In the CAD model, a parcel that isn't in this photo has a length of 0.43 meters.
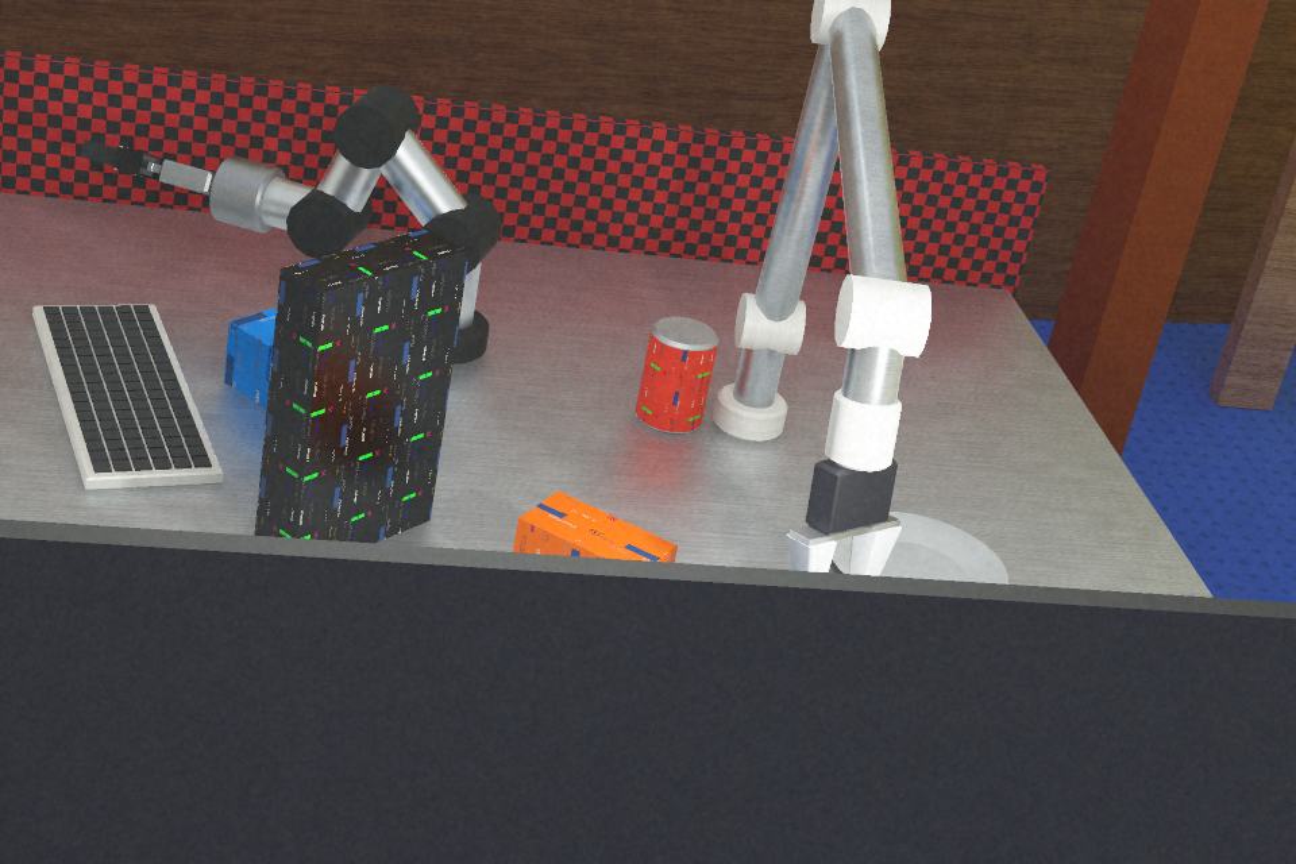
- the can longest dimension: 0.13 meters
